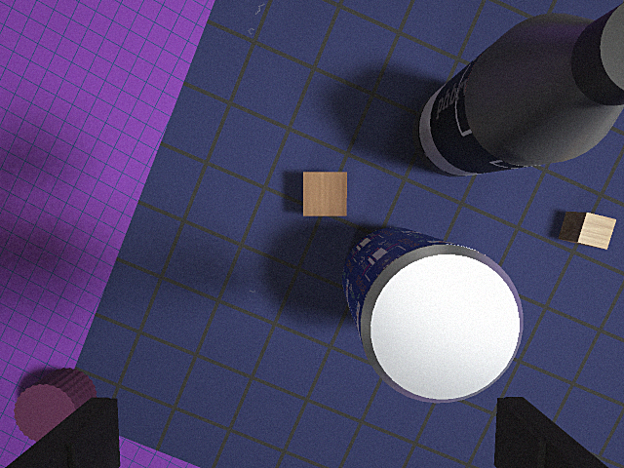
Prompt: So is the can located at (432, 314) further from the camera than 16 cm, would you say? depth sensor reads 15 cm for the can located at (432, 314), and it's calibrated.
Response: Nope.

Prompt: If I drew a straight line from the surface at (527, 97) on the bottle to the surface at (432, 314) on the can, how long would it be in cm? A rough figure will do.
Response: 8

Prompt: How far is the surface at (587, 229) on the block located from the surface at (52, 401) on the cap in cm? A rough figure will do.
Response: 34

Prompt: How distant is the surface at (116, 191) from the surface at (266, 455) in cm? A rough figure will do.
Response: 20

